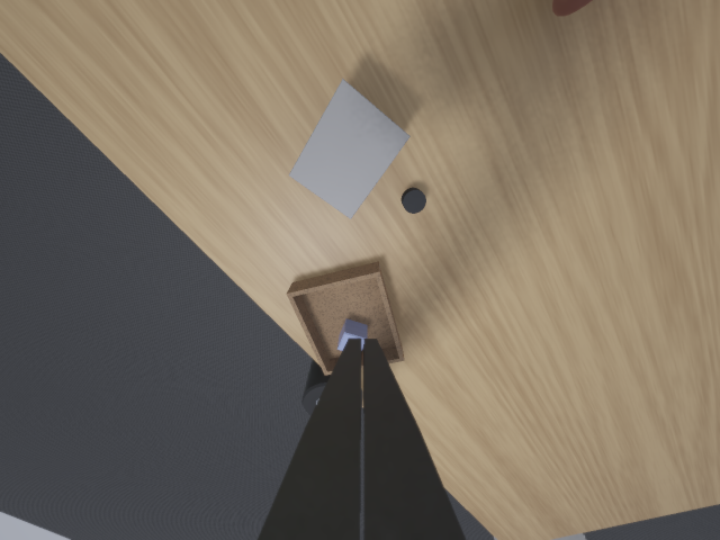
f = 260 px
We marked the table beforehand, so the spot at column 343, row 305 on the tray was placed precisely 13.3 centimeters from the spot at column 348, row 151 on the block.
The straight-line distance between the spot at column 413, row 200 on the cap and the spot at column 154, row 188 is 19 centimeters.
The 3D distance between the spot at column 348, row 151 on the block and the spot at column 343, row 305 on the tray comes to 13.3 centimeters.
